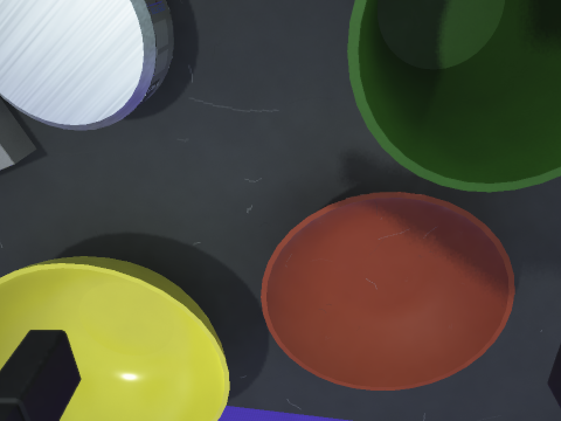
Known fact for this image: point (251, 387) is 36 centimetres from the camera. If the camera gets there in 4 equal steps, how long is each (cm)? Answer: 9 centimetres.
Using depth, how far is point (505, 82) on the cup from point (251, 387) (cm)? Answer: 27.2 centimetres.
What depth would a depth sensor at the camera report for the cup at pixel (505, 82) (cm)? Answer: 19.7 centimetres.
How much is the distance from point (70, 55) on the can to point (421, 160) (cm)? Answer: 15.9 centimetres.
